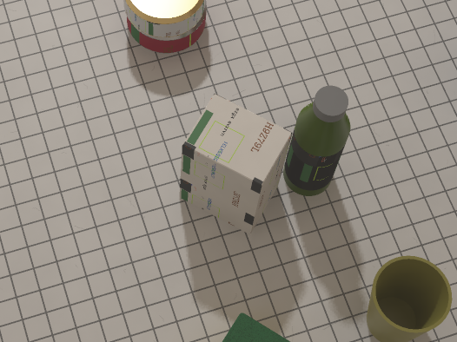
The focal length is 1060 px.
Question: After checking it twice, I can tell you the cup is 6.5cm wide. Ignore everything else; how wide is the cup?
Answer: 6.5cm

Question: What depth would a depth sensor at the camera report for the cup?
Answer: 84cm

